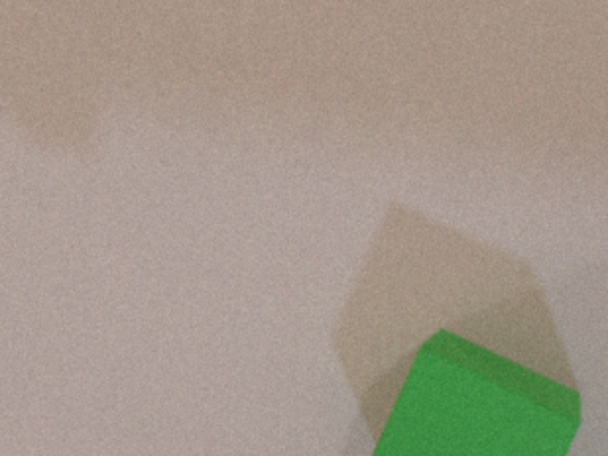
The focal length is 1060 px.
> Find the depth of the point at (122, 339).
6.2in
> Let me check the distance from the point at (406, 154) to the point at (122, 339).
2in
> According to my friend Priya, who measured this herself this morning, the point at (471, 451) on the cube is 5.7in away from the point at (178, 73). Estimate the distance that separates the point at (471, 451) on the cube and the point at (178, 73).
5.7in
